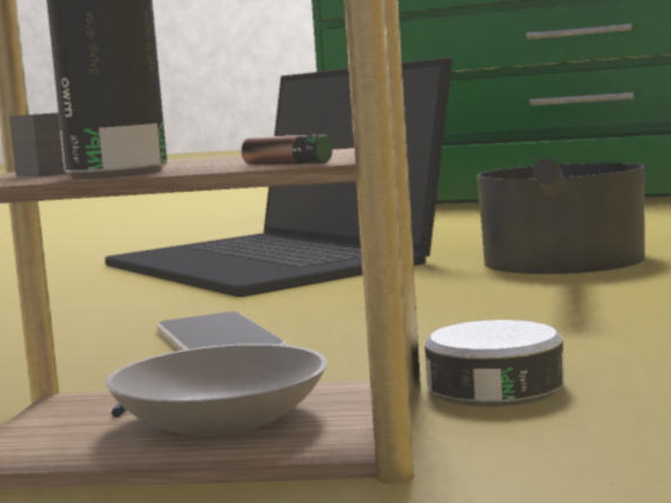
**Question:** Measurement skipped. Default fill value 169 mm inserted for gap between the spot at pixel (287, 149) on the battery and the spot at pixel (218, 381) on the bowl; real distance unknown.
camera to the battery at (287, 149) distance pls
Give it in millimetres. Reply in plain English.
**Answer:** Maybe 539 mm.

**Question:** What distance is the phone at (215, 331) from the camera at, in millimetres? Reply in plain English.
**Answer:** Somewhere near 865 mm.

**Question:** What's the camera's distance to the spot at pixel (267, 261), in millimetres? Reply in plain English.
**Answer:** It's about 1193 mm away.

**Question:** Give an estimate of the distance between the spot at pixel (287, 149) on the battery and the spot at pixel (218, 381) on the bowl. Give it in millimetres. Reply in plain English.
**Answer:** approx 187 mm

